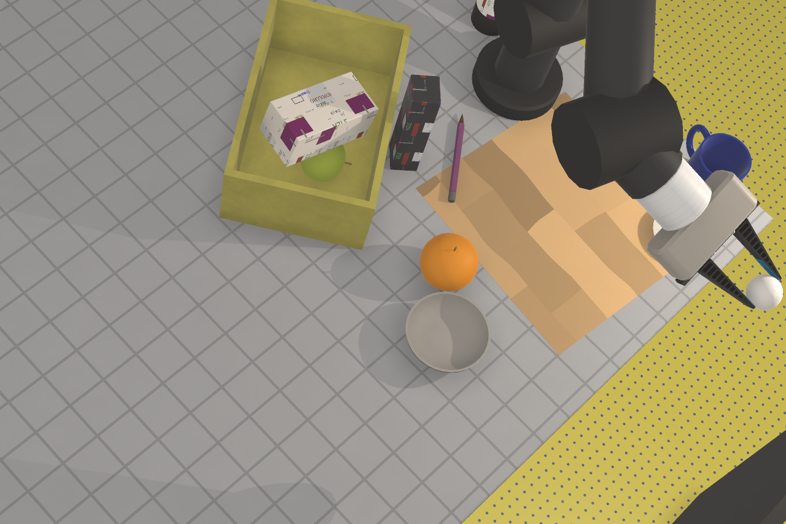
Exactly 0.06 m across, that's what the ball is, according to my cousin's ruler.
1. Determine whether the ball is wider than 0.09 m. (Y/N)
N
